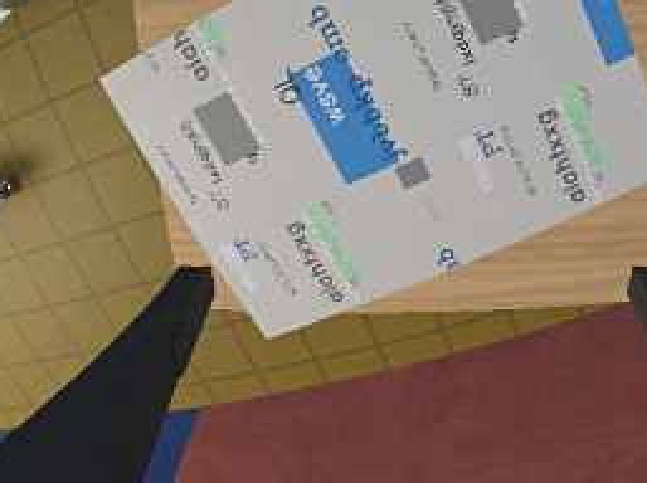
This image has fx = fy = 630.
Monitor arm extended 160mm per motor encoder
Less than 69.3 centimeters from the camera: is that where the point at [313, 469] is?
No.
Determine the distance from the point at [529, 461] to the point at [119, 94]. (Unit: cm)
I'd say 62.1 centimeters.
